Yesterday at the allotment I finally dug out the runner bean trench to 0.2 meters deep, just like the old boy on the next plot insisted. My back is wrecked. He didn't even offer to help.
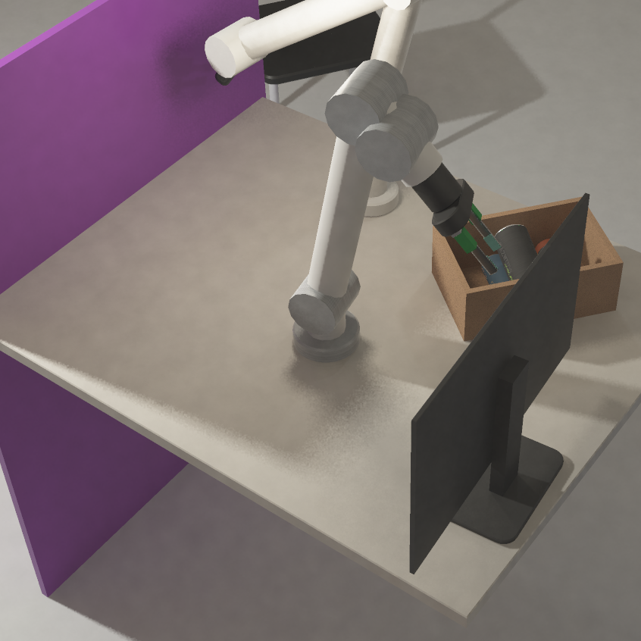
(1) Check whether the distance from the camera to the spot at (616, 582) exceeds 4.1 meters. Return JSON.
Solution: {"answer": false}
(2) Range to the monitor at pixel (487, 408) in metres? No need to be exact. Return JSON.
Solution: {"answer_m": 2}
